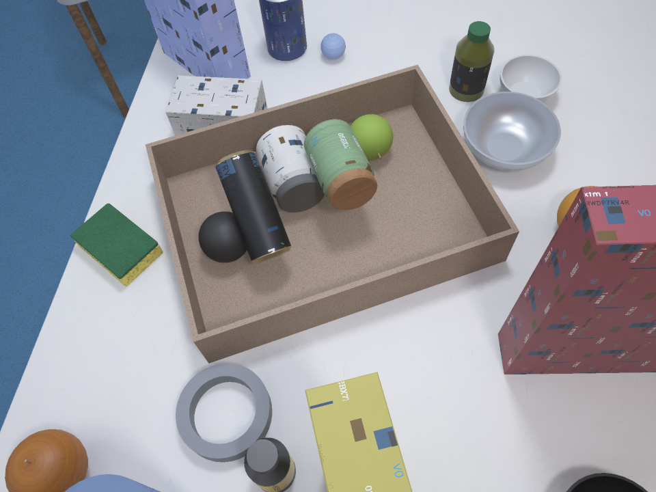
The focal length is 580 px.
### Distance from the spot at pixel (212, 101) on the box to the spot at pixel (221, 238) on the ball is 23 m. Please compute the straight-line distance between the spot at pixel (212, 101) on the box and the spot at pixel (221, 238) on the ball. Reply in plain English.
I think there's been a mix-up: it looks like 23.4 centimetres, not 23 m.

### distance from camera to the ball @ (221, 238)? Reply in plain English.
About 72 centimetres.

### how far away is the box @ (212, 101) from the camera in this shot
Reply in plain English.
Around 83.8 centimetres.

